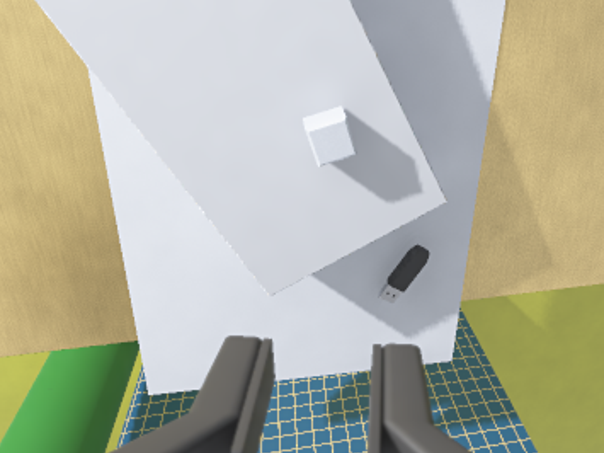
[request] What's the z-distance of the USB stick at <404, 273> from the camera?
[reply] about 323 mm
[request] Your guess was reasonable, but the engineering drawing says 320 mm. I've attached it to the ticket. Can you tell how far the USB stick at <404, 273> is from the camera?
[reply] 320 mm
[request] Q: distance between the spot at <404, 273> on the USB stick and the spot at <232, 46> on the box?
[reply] about 181 mm
